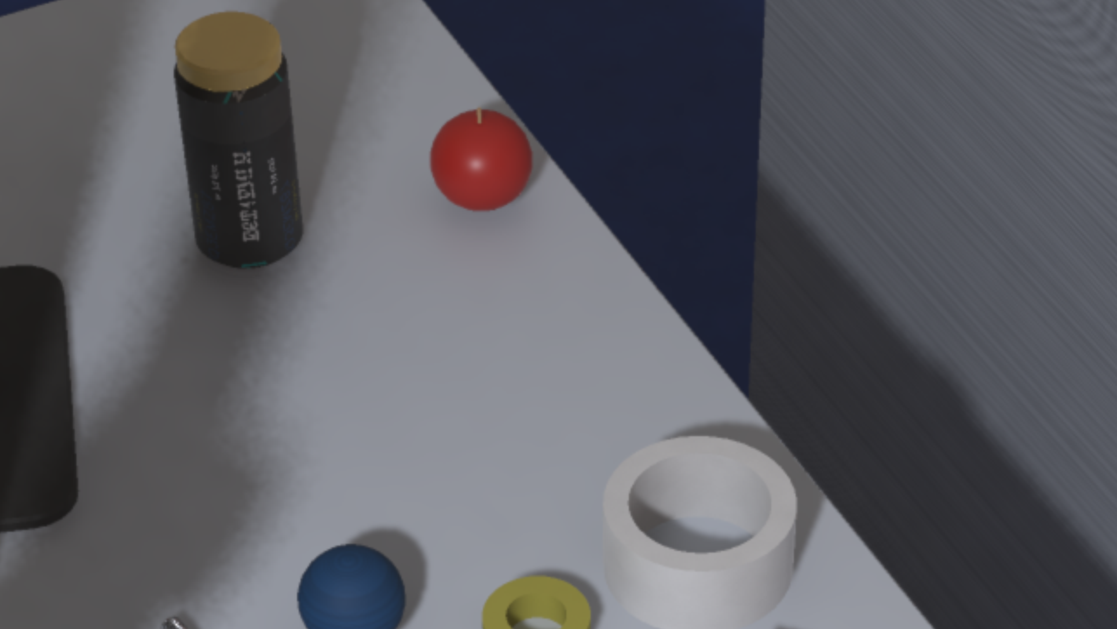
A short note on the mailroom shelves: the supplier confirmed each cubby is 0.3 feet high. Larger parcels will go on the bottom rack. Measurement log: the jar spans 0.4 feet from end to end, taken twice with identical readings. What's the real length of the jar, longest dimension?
0.4 feet end to end.
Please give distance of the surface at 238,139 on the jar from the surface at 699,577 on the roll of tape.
Straight line: 1 foot.
